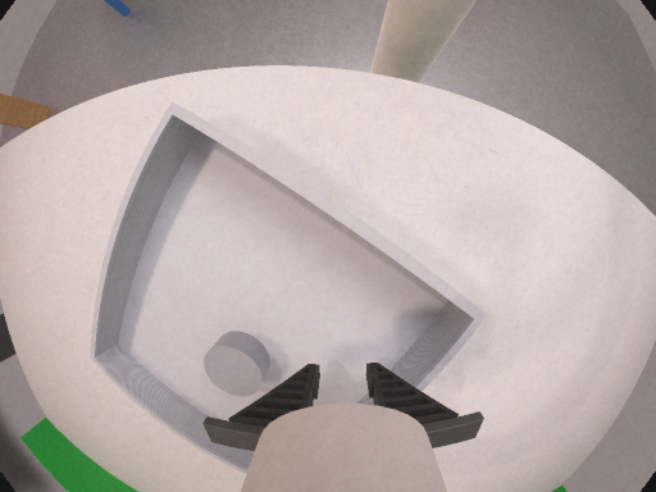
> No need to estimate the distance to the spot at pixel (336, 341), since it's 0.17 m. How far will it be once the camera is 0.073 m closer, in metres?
0.097 m
